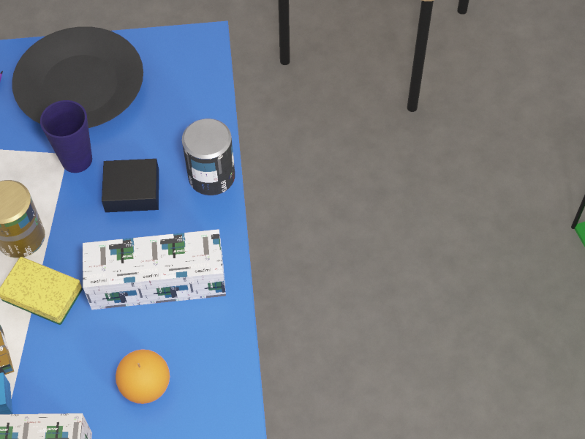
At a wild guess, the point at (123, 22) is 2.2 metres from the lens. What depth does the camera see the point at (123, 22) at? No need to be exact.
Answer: approximately 3 metres
